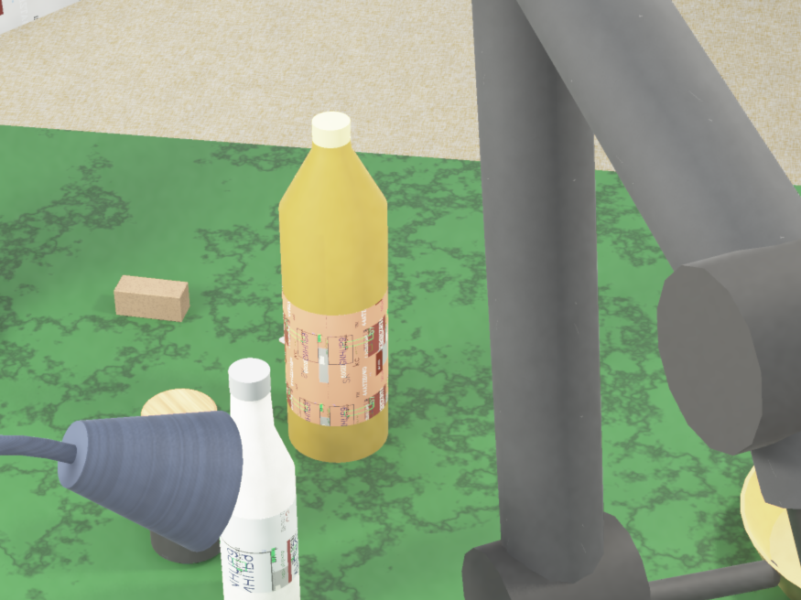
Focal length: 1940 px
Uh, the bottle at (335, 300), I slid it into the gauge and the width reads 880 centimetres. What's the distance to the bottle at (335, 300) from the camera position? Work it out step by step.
880 centimetres can't be right, so I'll go by the picture.
Real size ≈ 8.6 cm
Edges: (282, 287), (387, 286)
Size in pixels = √((387 - 282)² + (287 - 286)²) = 105 px
Depth = focal length × real size / size in pixels = 1940 × 8.6 / 105 = 158.9 cm
